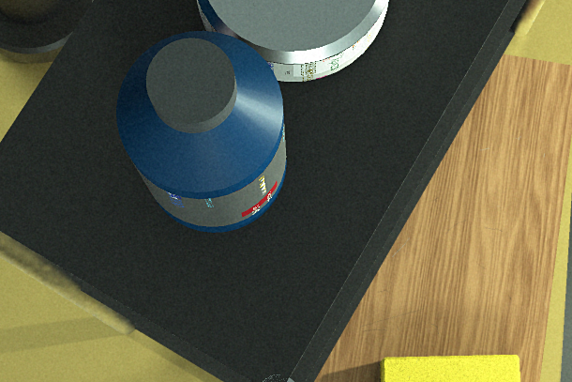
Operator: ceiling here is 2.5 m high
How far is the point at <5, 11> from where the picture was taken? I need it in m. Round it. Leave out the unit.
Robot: 1.05
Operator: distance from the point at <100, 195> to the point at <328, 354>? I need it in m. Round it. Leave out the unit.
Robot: 0.53
